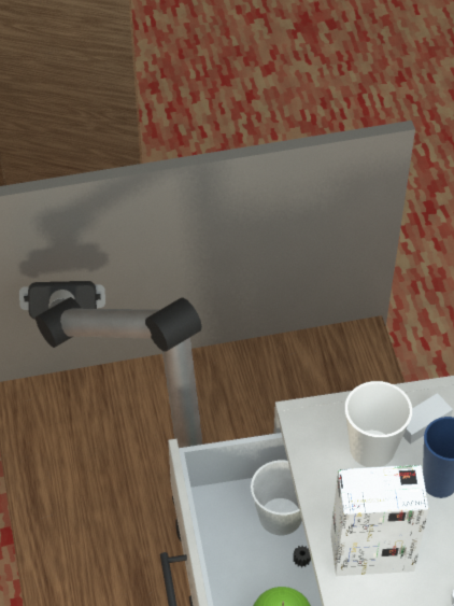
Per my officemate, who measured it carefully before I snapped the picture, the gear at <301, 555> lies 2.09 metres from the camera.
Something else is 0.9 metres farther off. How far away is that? 2.99 metres
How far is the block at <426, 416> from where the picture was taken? 2.06 metres
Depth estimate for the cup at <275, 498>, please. 2.17 metres
